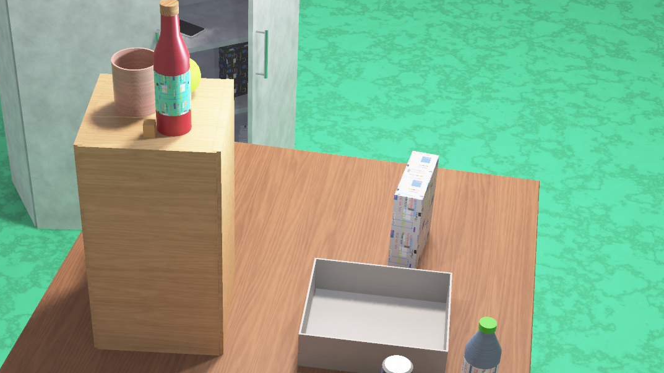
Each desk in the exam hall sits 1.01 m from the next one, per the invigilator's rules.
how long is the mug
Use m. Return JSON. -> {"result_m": 0.12}
